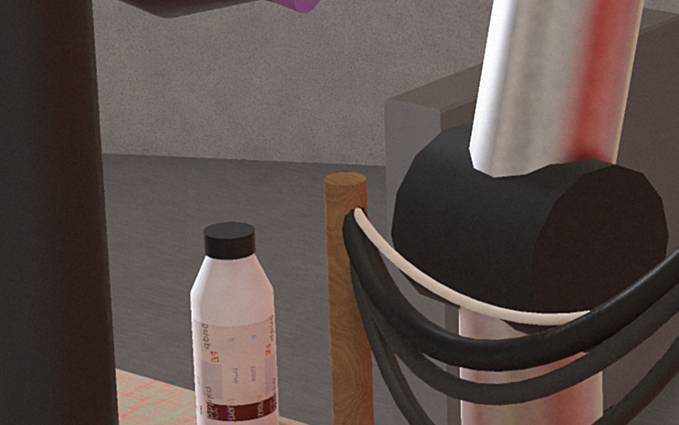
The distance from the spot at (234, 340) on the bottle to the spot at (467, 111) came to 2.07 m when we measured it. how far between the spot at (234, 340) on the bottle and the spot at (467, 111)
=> 2.07 m
